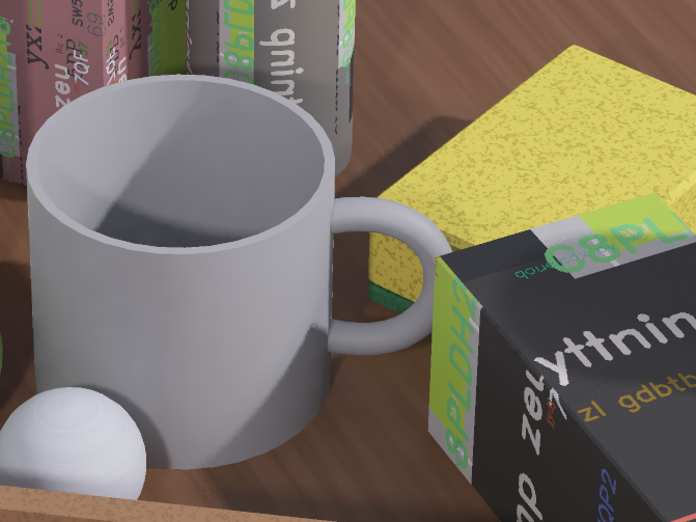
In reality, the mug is 0.116 m wide.
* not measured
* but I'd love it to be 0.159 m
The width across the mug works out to 0.116 m.
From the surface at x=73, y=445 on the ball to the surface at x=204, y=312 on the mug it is 0.054 m.
